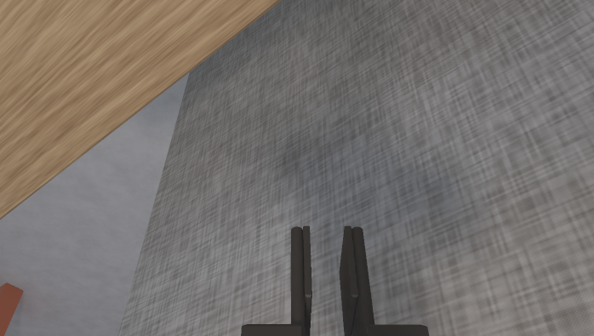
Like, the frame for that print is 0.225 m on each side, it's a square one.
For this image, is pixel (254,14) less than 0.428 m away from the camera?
Yes.
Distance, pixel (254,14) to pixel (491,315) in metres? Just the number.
0.207
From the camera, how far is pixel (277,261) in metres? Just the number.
0.433
